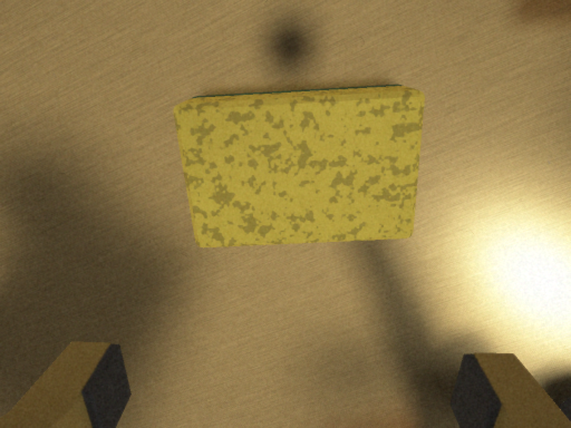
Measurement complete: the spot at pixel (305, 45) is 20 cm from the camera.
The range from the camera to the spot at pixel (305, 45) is 20 cm.
